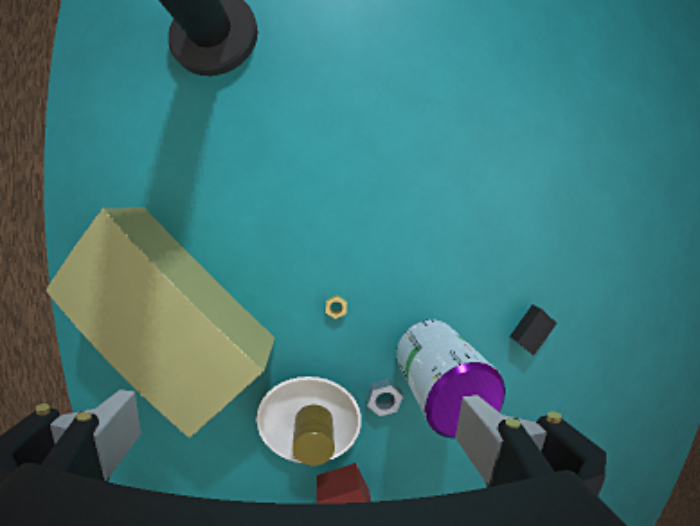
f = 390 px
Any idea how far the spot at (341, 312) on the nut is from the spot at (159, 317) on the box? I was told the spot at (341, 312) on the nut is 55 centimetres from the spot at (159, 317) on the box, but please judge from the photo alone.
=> Around 16.7 centimetres.
